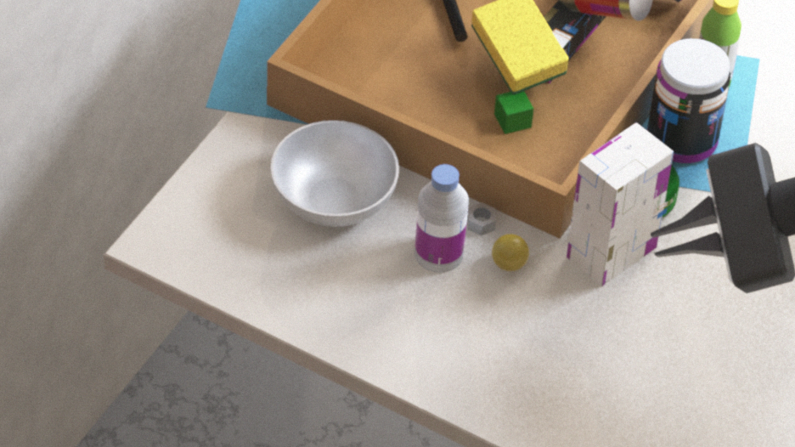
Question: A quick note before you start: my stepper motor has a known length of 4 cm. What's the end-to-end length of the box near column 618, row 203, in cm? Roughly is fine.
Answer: 19 cm

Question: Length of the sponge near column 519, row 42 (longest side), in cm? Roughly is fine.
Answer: 12 cm

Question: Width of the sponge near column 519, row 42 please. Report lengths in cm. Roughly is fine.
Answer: 8 cm

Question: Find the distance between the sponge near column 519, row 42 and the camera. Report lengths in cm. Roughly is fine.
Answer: 327 cm

